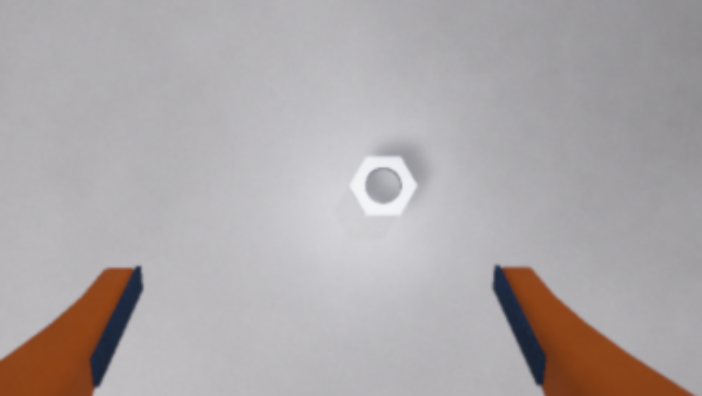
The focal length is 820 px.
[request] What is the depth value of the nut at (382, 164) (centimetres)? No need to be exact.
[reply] 23 cm
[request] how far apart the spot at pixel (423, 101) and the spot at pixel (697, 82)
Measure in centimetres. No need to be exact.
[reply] 8 cm
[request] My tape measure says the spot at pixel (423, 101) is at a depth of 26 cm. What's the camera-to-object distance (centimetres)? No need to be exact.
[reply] 26 cm
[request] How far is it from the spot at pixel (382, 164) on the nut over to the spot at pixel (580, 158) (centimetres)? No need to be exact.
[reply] 6 cm
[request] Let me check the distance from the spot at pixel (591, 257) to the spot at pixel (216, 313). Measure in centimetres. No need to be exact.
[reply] 12 cm
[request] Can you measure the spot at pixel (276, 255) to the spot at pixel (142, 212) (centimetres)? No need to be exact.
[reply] 5 cm
